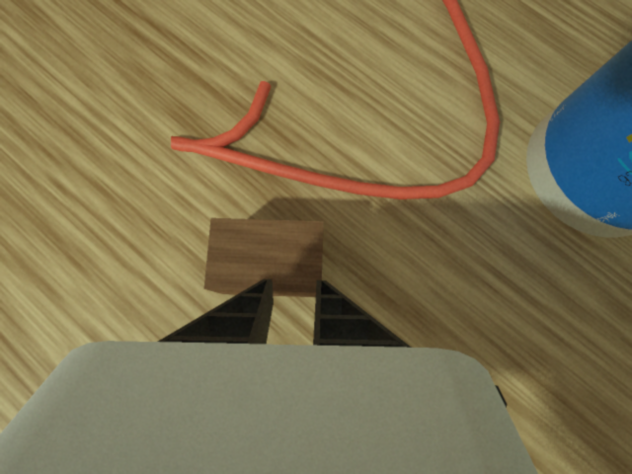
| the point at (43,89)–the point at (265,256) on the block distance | 15 centimetres |
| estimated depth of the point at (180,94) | 18.9 centimetres |
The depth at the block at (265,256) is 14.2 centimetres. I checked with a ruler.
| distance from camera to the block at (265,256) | 14.2 centimetres |
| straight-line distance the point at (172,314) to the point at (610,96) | 18.7 centimetres |
